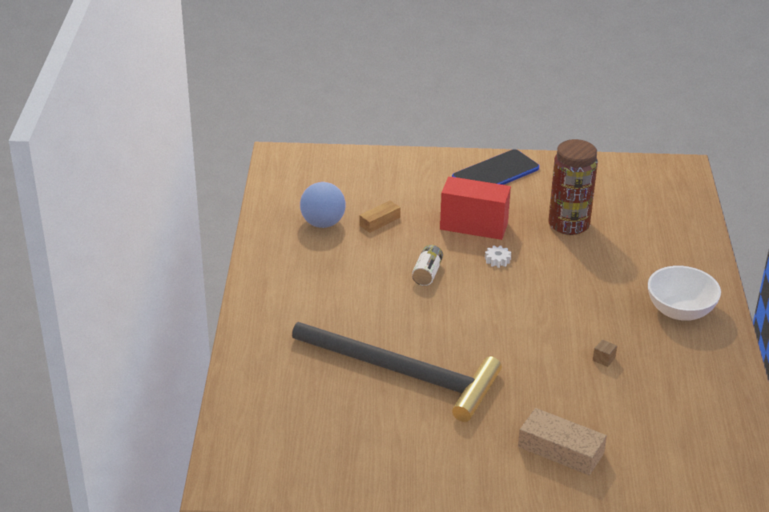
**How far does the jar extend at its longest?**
0.15 metres

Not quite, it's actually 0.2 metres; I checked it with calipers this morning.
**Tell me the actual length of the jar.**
0.2 metres

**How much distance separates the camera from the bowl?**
2.77 metres

